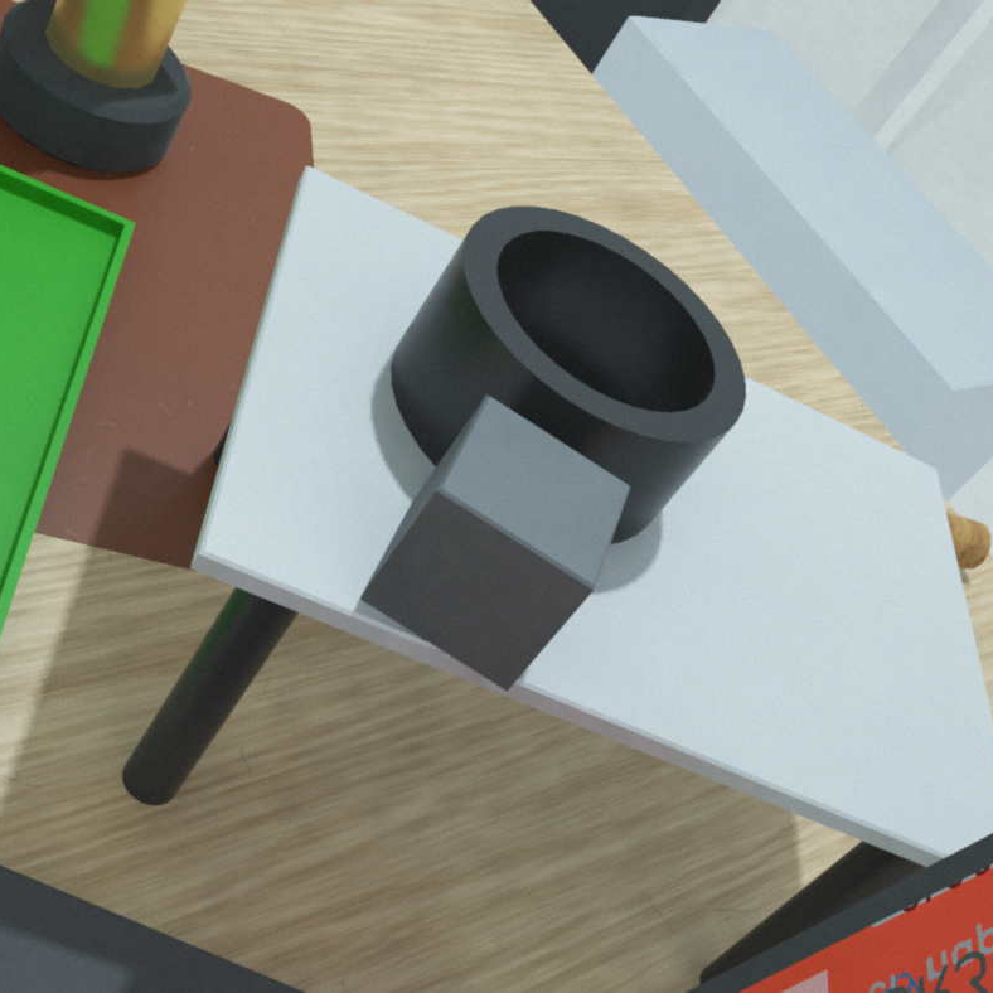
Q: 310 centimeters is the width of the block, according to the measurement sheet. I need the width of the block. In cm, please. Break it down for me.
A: 310 centimeters can't be right, so I'll go by the picture.
Distance from the camera ≈ 40.0 cm
Edge pixels: (418, 493), (584, 599)
Span in pixels = sqrt((584 - 418)^2 + (599 - 493)^2) = 197 px
Focal length ≈ 1600 px
Real span = distance from the camera * span in pixels / focal length = 40.0 * 197 / 1600 = 4.9 cm
